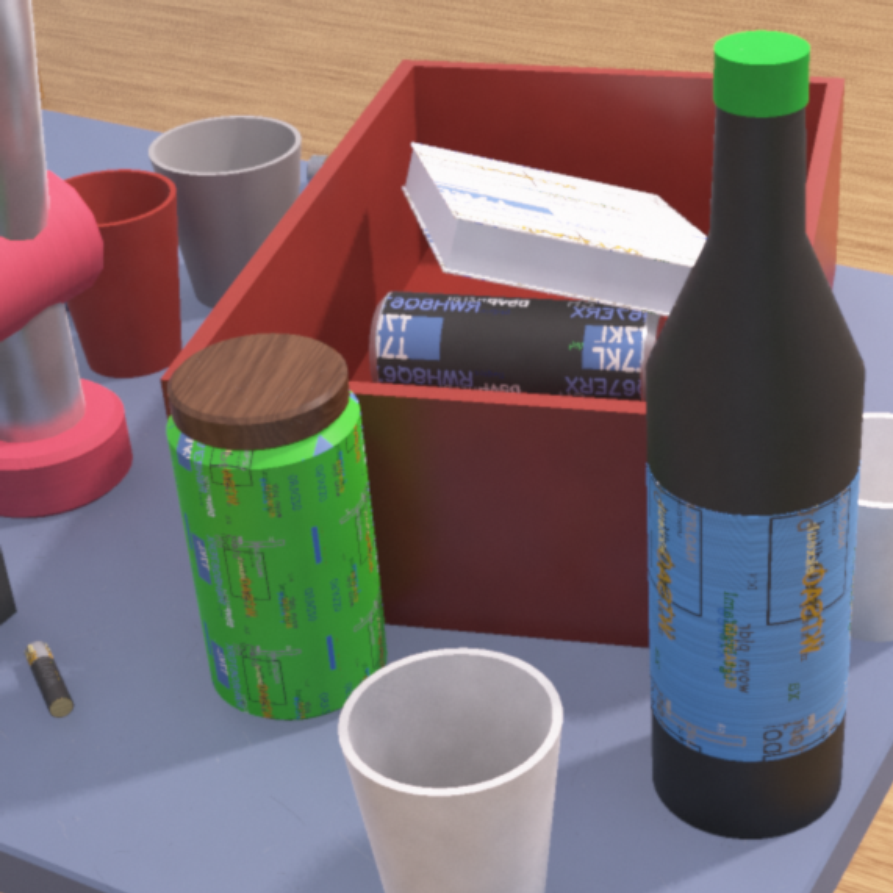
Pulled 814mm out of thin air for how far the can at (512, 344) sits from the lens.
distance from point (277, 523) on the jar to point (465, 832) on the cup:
167mm.
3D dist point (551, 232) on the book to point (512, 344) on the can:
56mm.
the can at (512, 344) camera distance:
841mm.
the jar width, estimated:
73mm.
